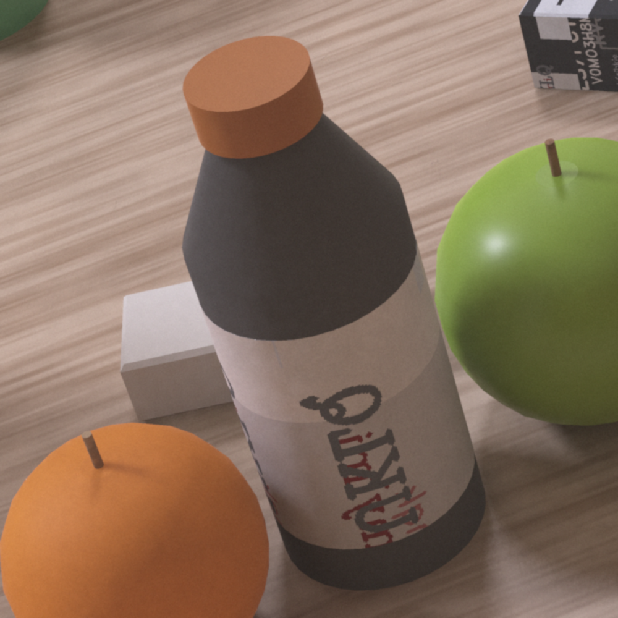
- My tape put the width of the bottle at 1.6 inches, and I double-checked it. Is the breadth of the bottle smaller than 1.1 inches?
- no
